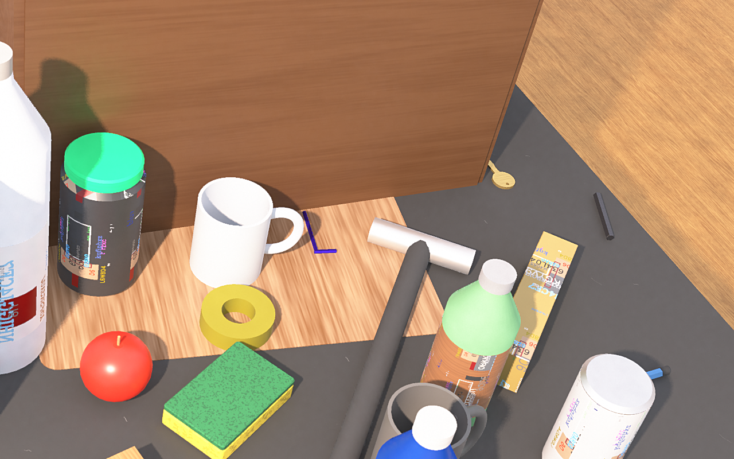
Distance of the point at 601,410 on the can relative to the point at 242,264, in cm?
37 cm
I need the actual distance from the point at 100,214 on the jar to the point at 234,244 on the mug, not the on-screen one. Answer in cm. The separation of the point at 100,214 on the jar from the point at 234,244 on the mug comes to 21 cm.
21 cm
